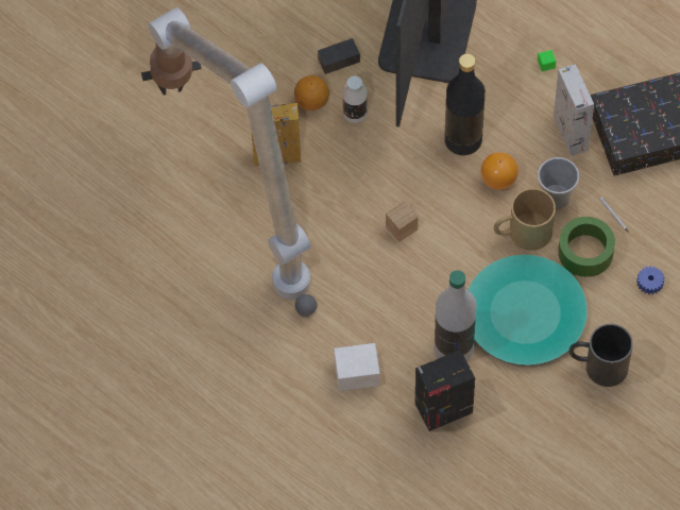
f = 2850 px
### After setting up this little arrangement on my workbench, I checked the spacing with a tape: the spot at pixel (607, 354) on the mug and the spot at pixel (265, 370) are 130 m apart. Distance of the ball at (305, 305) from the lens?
about 5.48 m

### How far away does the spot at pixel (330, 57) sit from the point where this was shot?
about 5.75 m

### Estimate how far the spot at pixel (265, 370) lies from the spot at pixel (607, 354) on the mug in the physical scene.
130 m can't be right. It looks like about 0.66 m.

